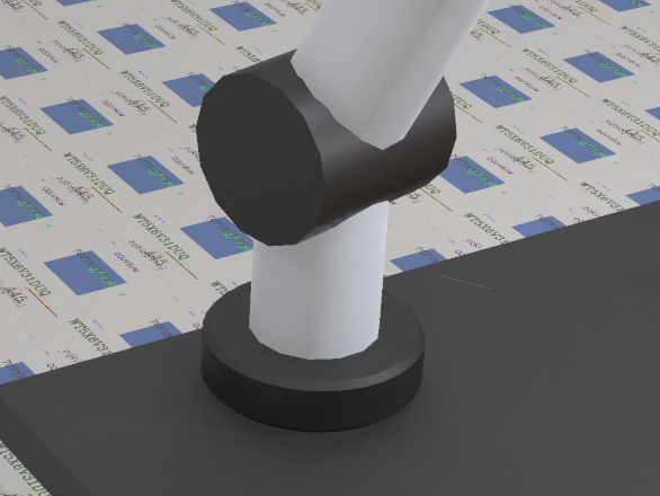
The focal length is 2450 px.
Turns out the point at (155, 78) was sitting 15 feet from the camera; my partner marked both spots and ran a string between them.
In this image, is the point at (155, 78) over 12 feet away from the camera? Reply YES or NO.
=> YES
